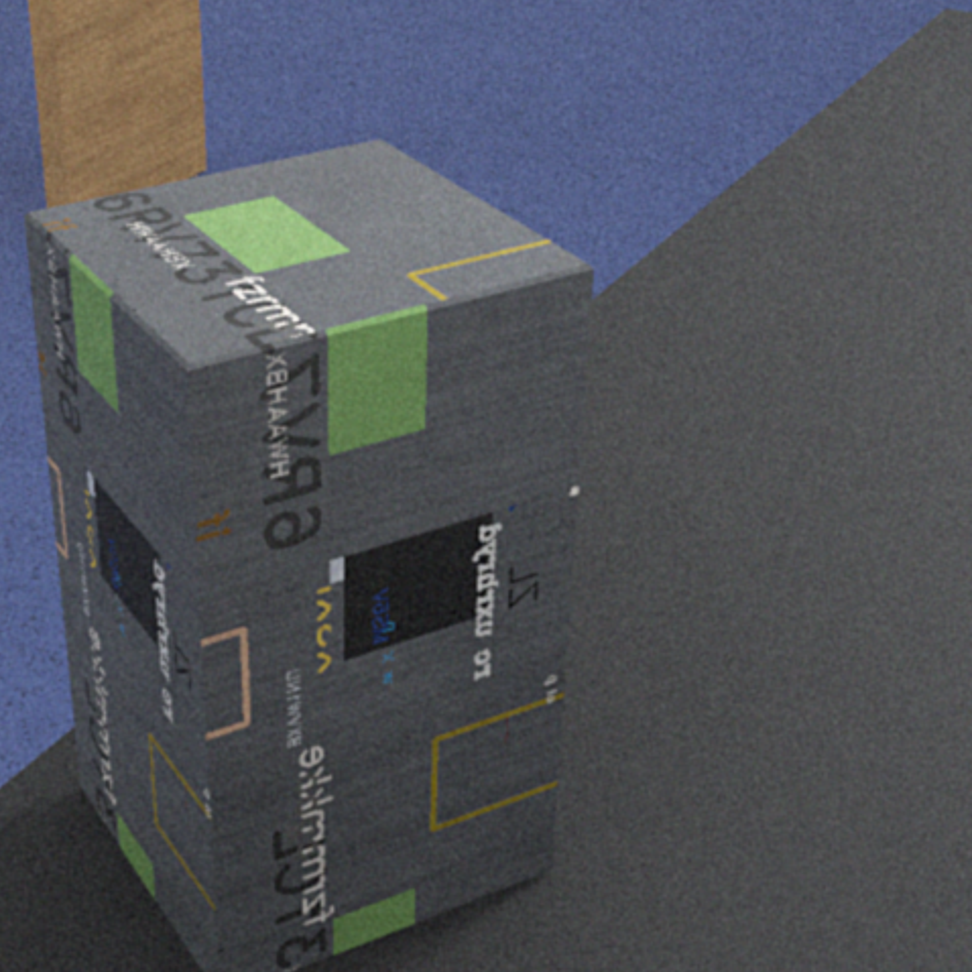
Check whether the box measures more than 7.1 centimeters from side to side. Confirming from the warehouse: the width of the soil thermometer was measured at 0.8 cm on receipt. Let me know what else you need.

Yes

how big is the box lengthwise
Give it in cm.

15.1 centimeters

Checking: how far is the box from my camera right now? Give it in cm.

31.1 centimeters

